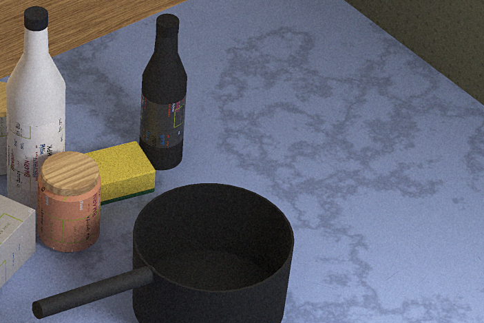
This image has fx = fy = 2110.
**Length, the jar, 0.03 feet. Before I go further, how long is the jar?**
It looks closer to 0.4 feet, so I'd double-check that 0.03 feet.

